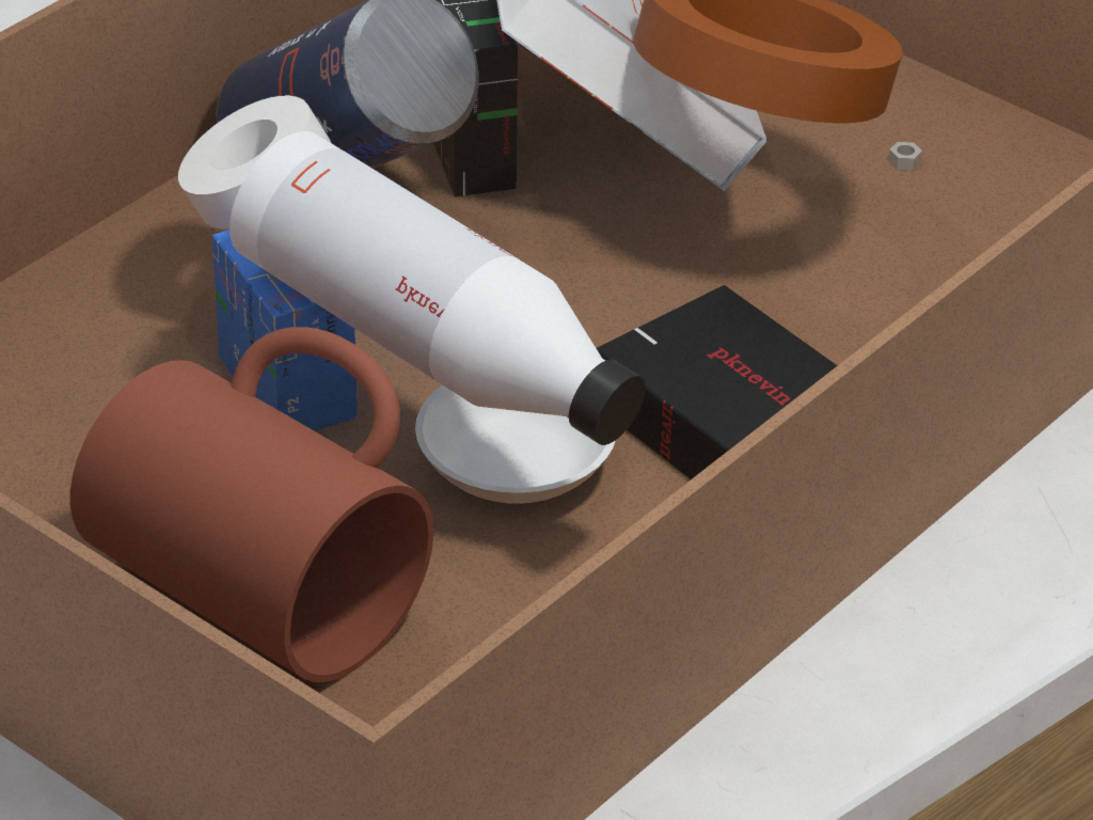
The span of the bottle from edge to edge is 0.06 m.
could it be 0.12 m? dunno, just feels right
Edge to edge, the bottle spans 0.06 m.
